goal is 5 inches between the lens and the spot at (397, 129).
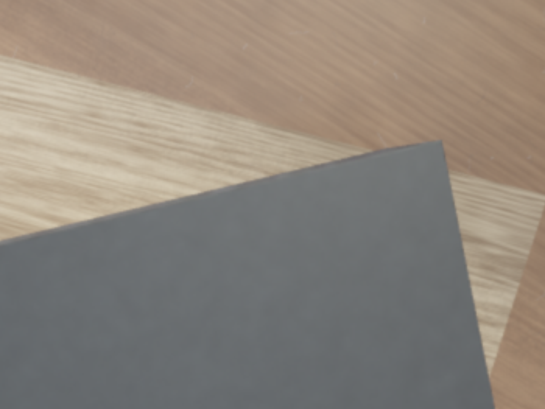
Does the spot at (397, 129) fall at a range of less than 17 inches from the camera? yes
